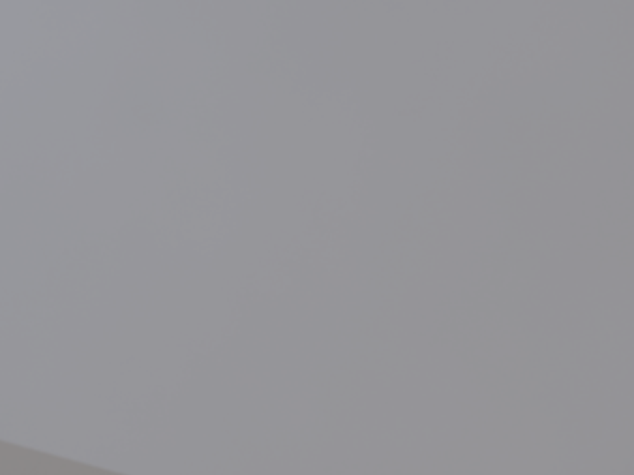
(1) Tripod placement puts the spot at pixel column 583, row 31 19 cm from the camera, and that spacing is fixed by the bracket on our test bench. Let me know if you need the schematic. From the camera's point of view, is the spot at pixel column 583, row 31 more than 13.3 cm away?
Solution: yes
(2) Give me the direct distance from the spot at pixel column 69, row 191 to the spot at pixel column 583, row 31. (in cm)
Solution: ~8 cm
